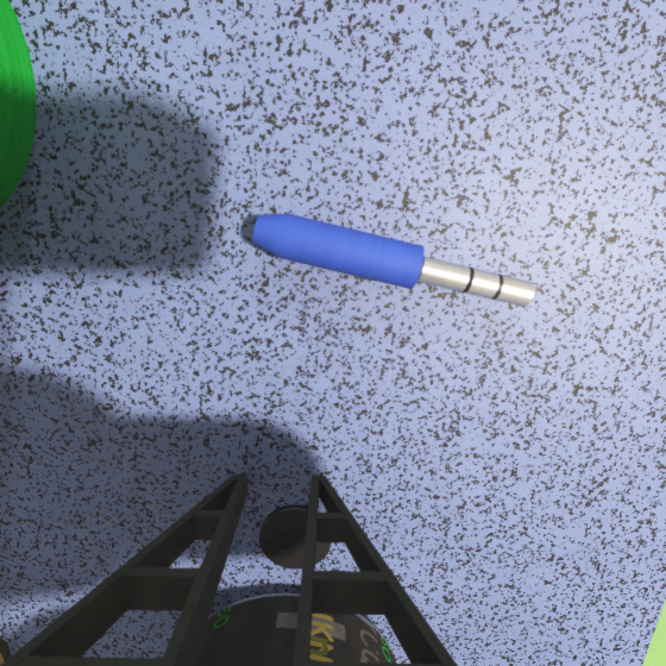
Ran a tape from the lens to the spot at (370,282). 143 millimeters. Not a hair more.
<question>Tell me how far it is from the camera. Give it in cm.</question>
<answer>14.3 cm</answer>
